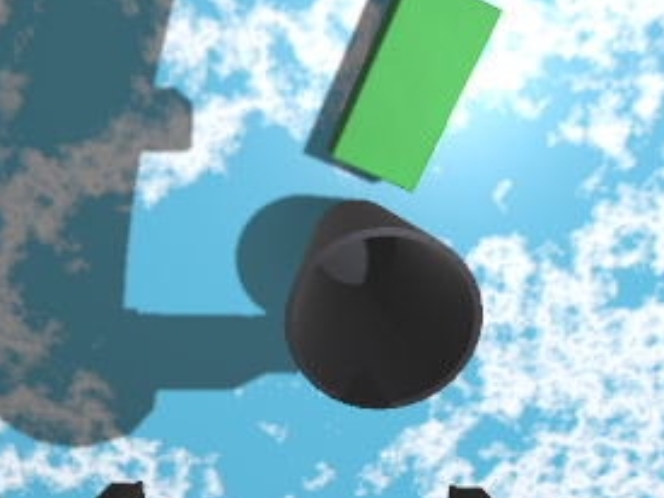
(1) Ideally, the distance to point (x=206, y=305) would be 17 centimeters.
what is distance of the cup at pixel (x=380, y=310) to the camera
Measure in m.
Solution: ~0.265 meters
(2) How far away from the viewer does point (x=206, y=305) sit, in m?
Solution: ~0.3 meters
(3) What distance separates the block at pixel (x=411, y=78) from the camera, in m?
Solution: ~0.225 meters
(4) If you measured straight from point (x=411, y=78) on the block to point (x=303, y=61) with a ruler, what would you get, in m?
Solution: ~0.067 meters
